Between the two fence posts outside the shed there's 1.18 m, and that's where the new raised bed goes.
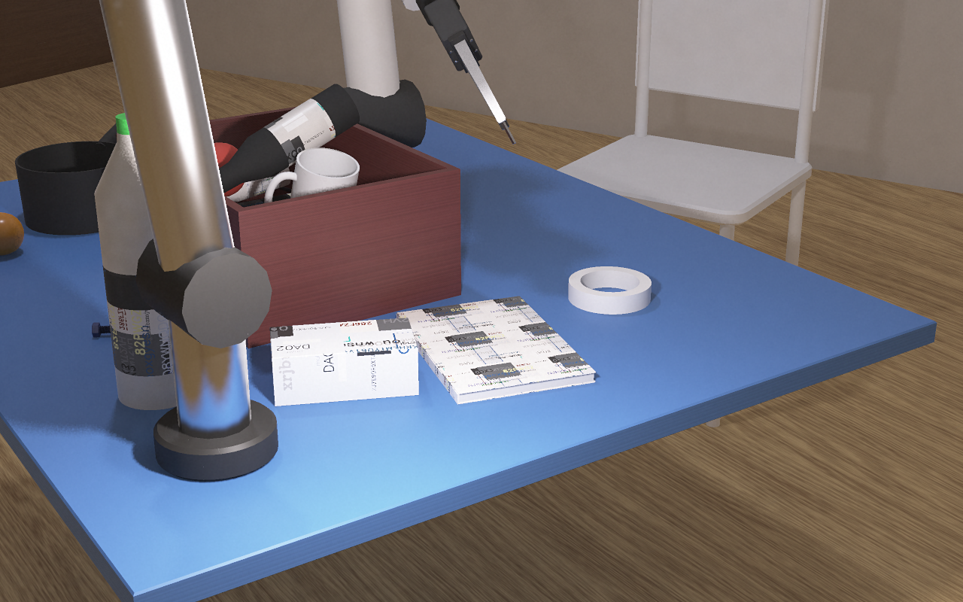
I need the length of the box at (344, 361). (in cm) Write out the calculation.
Depth ≈ 142.5 cm
Opposite edges: (273, 366), (417, 356)
Size in the image = √((417 − 273)² + (366 − 356)²) = 144 px
Focal length ≈ 1330 px
Actual size = depth × size in the image ÷ focal length = 142.5 × 144 ÷ 1330 = 15.4 cm
